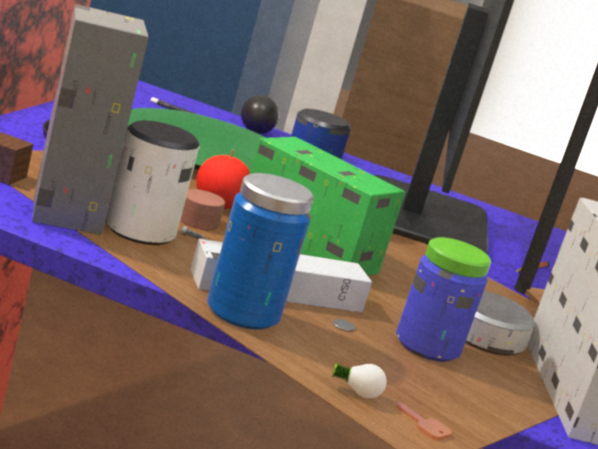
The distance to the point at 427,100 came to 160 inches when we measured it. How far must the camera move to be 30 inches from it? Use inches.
130 inches
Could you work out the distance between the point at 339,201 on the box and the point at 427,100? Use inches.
112.2 inches
